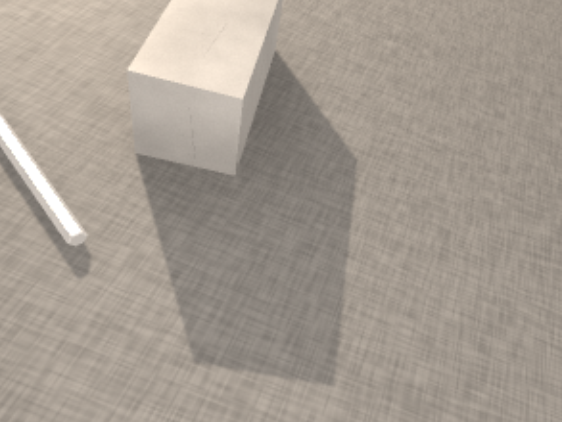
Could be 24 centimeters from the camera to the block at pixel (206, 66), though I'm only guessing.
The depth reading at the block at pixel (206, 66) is 21 centimeters.
